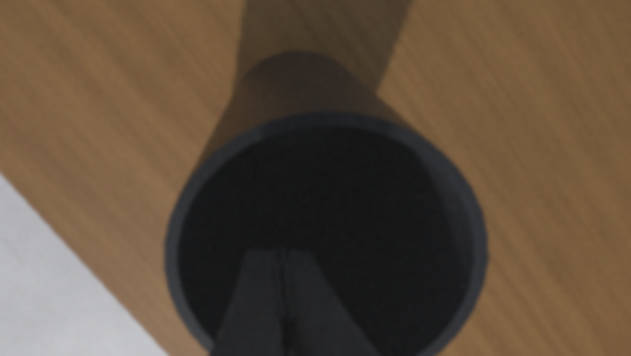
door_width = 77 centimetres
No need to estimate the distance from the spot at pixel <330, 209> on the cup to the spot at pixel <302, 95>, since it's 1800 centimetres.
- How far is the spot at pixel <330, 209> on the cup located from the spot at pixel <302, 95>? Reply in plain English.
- That 1800 centimetres doesn't fit this picture. I'd estimate 8 centimetres.
